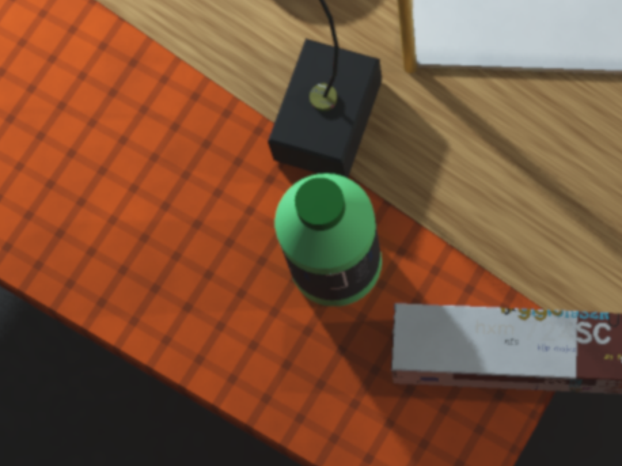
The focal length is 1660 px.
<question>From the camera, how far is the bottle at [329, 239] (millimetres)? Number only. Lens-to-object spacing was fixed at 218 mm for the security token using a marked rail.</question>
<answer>1011</answer>
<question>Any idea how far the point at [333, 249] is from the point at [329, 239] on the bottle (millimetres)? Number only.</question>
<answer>8</answer>
